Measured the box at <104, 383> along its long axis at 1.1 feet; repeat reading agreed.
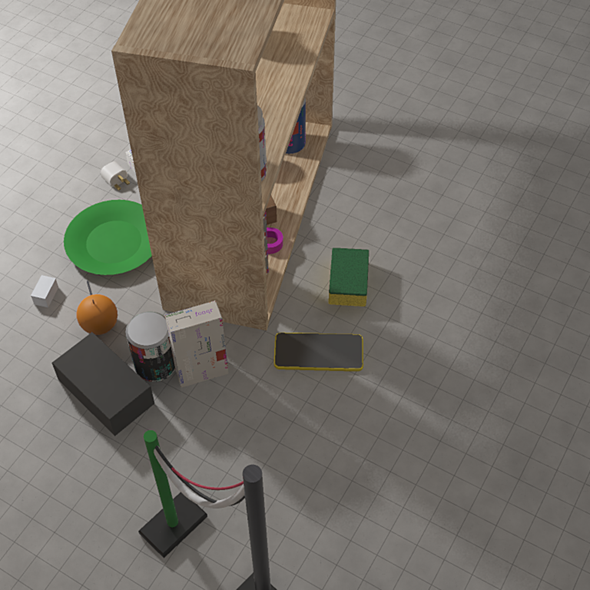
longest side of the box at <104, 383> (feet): 1.1
